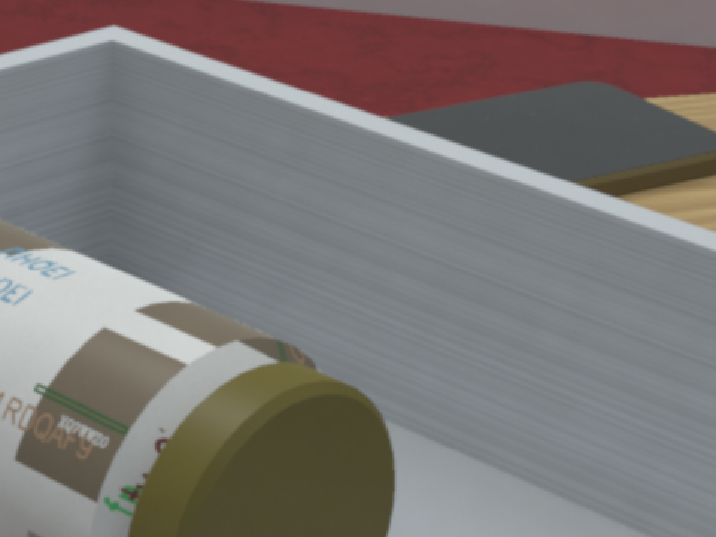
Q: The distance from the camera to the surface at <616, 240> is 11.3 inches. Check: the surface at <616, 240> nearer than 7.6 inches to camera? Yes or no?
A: no
